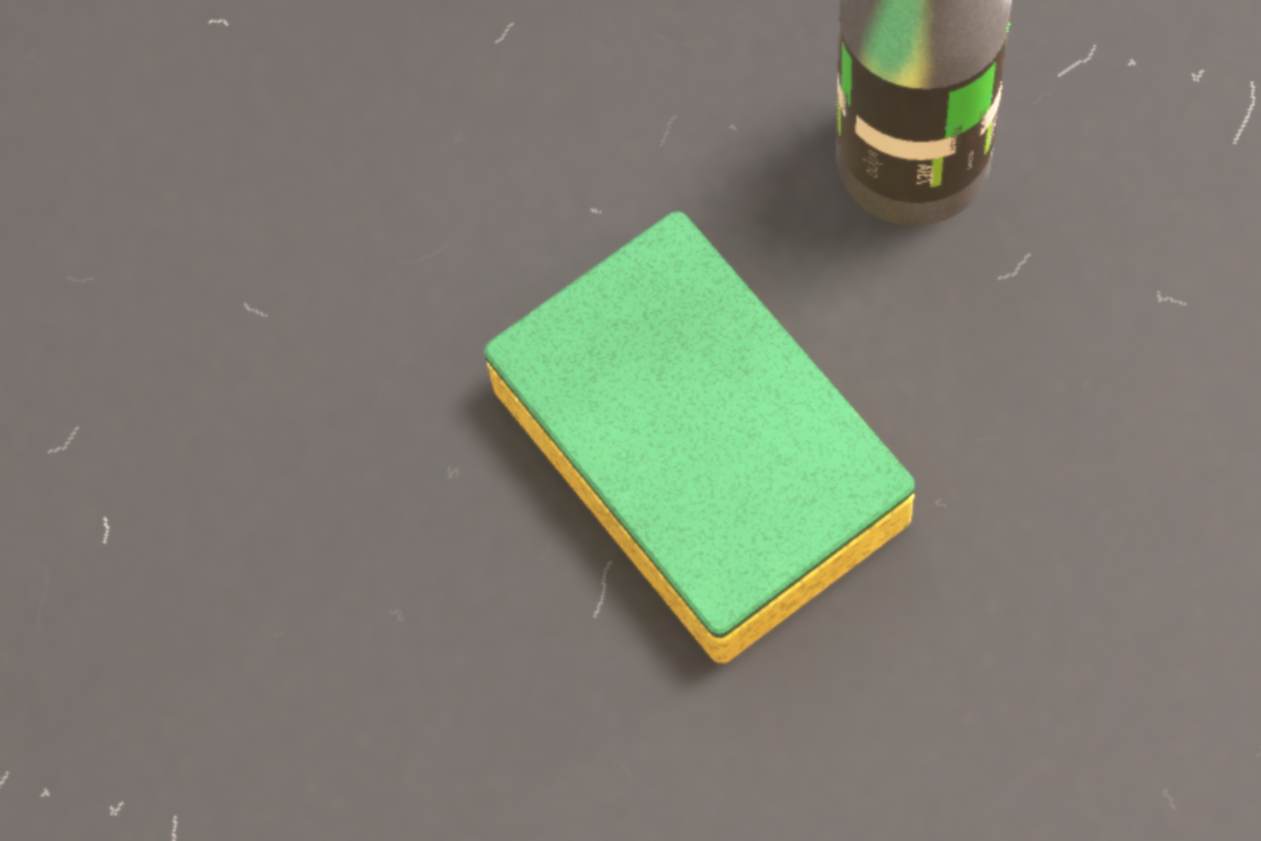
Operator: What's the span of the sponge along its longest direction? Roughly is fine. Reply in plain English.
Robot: 4 inches end to end.
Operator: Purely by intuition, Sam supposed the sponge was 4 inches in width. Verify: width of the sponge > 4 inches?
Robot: No
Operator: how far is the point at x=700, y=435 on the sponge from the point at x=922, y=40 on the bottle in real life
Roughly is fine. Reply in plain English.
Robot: roughly 5 inches
